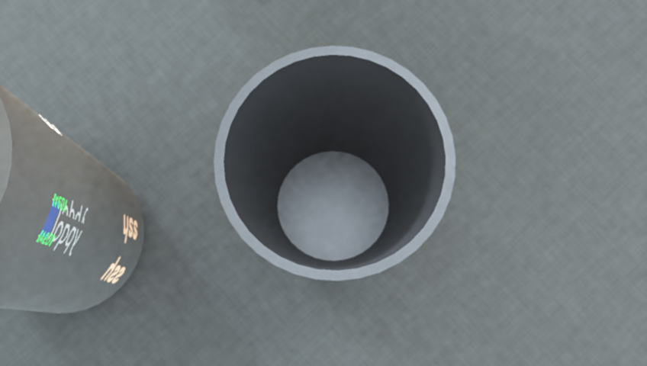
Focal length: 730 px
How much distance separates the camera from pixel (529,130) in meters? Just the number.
0.309

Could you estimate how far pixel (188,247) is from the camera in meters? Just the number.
0.299

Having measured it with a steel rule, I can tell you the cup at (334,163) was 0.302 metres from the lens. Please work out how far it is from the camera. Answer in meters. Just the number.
0.302

